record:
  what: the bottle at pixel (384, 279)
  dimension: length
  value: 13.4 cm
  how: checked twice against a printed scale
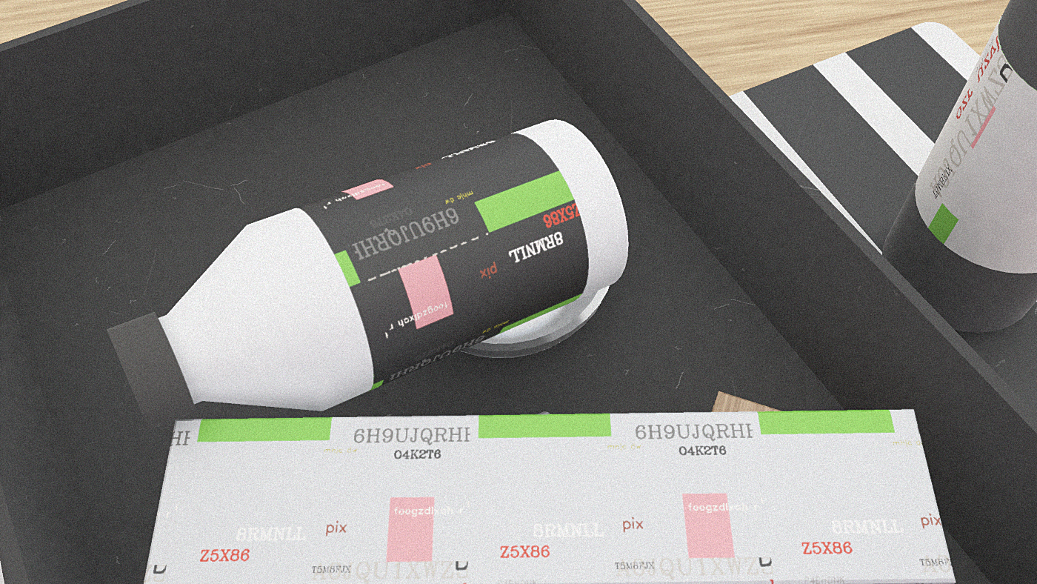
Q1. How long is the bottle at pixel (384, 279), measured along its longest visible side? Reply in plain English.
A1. The overall length of the bottle at pixel (384, 279) works out to 13.4 cm.

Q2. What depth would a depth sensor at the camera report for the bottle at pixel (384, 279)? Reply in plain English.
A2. Relative to the camera, the bottle at pixel (384, 279) sits at a depth of 23.7 cm.

